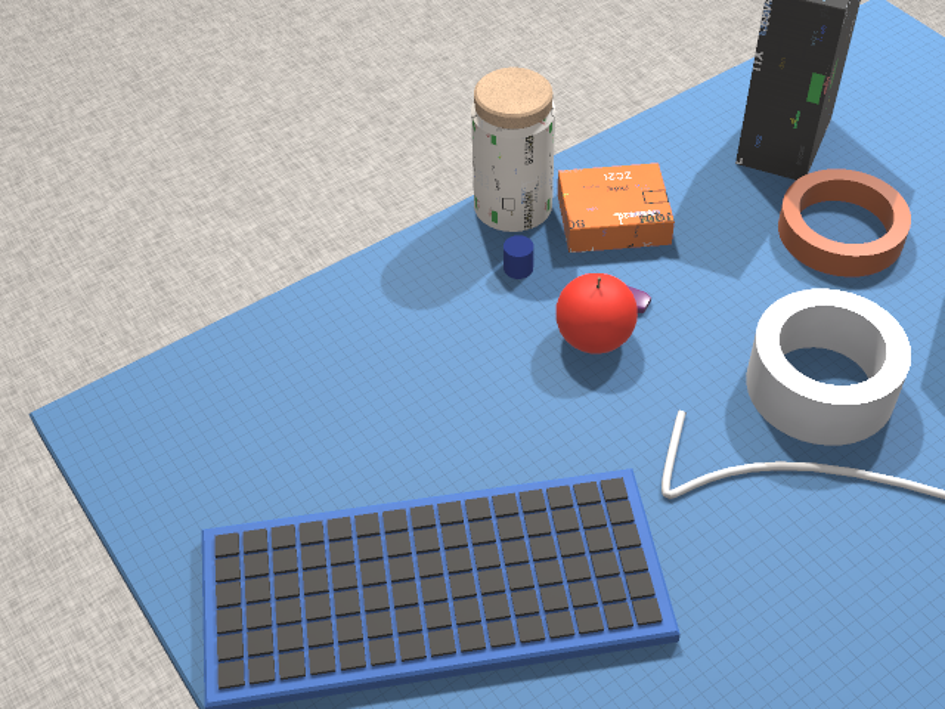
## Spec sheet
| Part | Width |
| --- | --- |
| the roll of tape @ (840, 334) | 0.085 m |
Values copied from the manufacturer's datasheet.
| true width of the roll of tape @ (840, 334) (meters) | 0.085 |
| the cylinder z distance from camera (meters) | 0.807 |
